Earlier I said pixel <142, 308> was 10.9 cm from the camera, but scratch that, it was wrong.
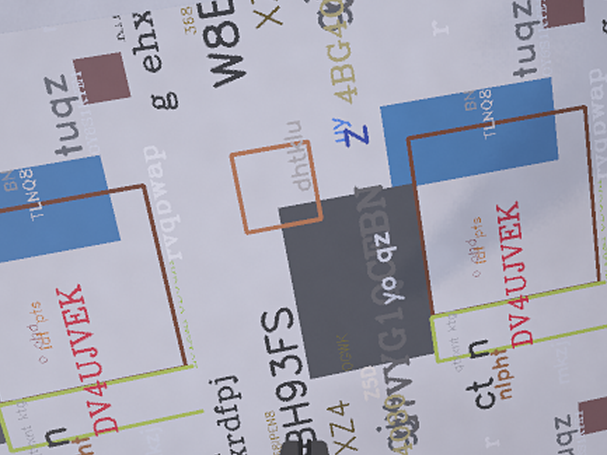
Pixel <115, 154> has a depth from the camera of 12.4 cm.
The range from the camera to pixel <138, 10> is 11.9 cm.
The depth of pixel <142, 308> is 13.2 cm.
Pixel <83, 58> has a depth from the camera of 12 cm.
